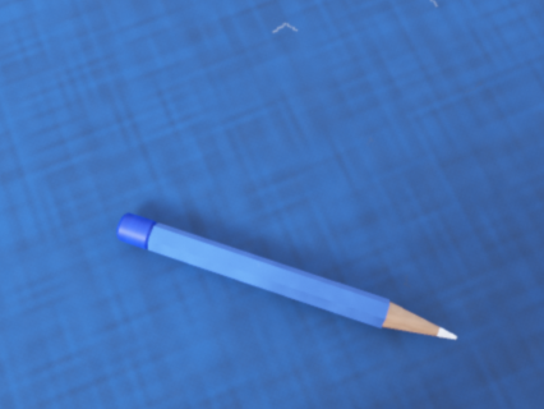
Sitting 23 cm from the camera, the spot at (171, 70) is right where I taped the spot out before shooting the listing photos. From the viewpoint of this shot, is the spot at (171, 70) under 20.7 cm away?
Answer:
no
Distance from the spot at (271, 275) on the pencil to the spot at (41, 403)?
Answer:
8.3 cm
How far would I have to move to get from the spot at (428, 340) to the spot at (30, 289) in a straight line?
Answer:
13.1 cm
